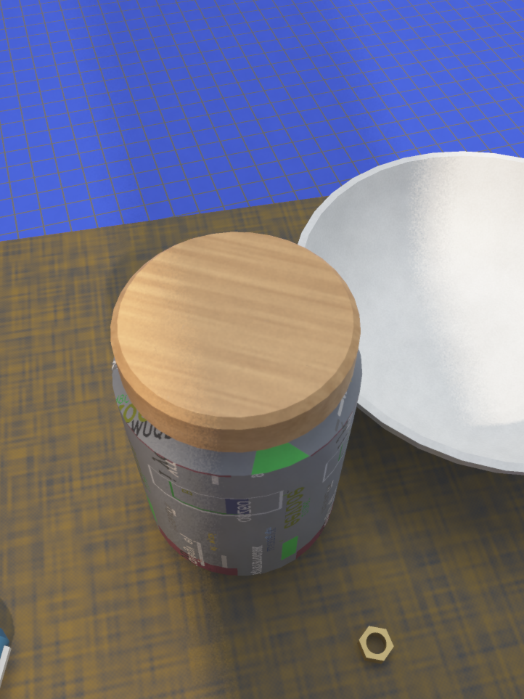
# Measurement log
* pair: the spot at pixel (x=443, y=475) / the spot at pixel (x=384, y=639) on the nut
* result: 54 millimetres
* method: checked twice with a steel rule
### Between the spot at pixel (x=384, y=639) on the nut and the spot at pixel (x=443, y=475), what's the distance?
54 millimetres.

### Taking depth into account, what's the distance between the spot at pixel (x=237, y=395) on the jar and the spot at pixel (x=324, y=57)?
271 millimetres.

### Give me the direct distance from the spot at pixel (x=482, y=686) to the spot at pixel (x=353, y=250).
140 millimetres.

